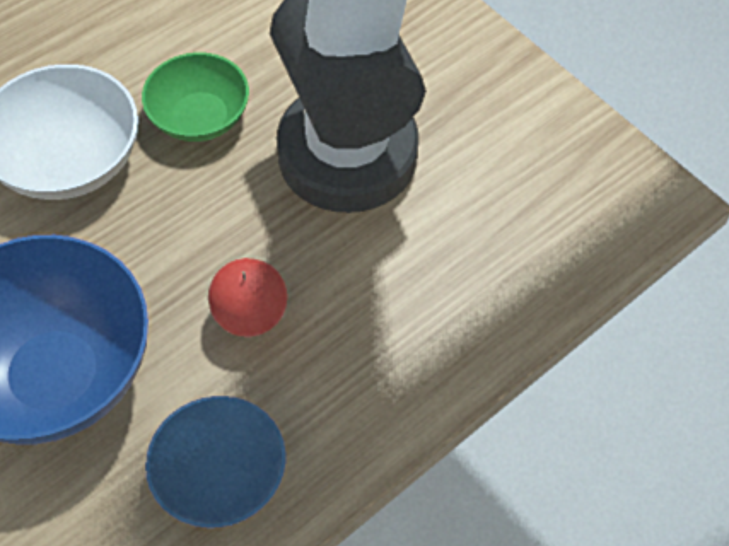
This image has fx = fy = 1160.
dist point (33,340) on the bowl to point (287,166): 25.8 centimetres.
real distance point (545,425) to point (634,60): 76 centimetres.
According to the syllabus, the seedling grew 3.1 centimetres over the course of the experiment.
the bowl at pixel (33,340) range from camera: 95.4 centimetres.
